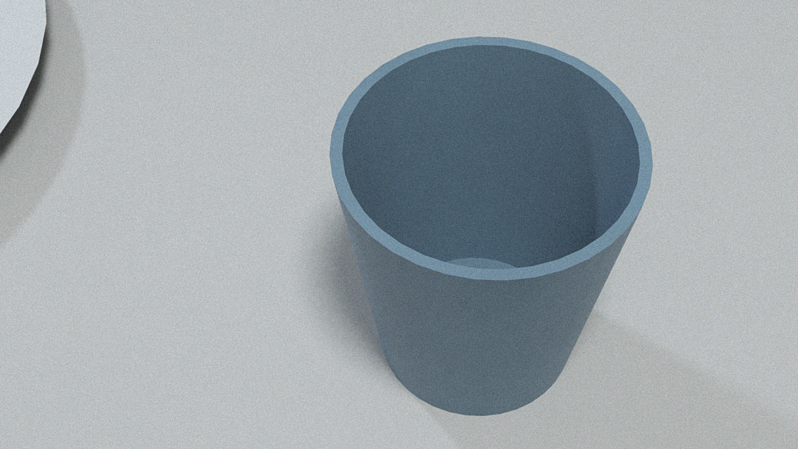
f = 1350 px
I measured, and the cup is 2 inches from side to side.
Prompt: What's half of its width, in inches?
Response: 1 inch

